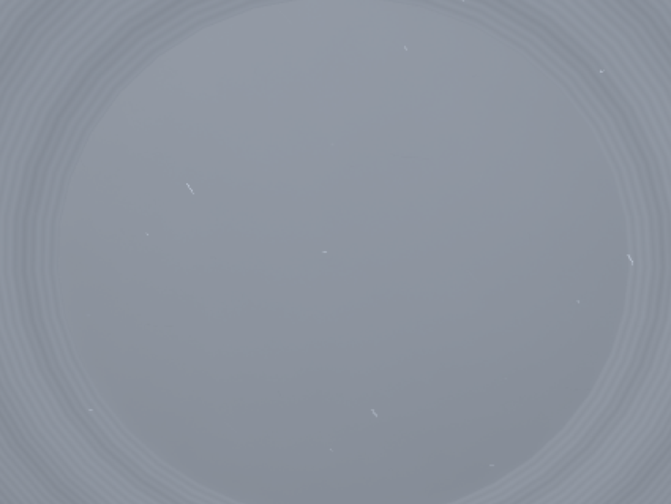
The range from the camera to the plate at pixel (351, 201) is 18.7 centimetres.
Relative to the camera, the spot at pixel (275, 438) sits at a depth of 21.5 centimetres.
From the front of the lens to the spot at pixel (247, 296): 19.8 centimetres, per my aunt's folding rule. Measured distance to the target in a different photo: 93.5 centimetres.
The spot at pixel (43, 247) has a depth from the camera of 19.4 centimetres.
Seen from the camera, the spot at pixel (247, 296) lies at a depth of 19.8 centimetres.
